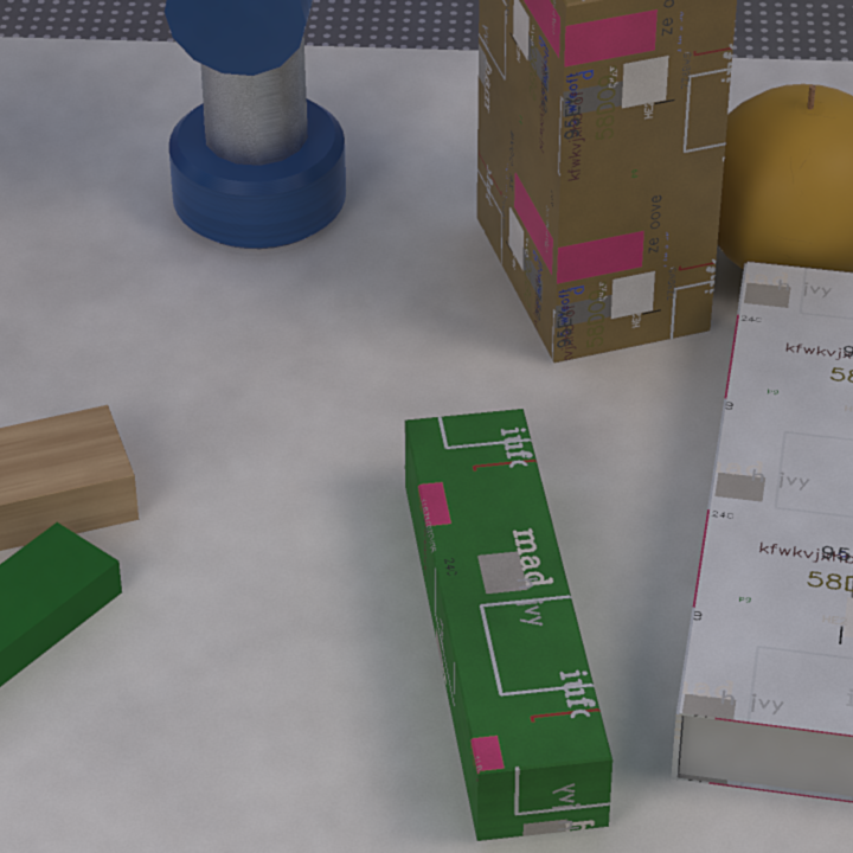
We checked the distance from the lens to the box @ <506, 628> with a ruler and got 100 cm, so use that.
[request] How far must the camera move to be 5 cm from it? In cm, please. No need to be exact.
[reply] 95 cm
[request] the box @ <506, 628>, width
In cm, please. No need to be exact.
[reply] 5 cm
